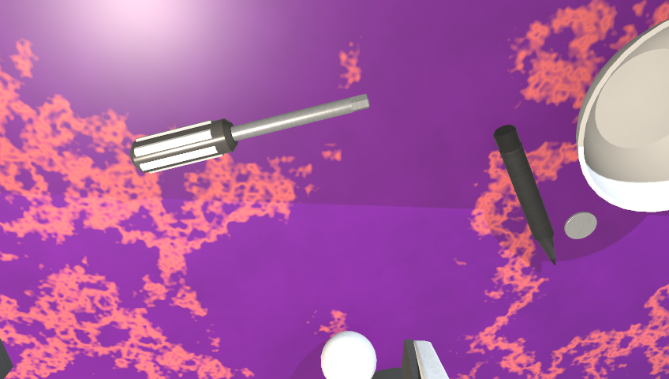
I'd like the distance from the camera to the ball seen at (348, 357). In camera coordinates, the ball seen at (348, 357) has a depth of 13 in.
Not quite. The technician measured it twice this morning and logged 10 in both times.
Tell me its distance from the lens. The camera sees the ball seen at (348, 357) at a depth of 10 in.
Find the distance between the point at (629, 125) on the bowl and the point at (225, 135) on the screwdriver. Between the point at (629, 125) on the bowl and the point at (225, 135) on the screwdriver, the distance is 8 in.
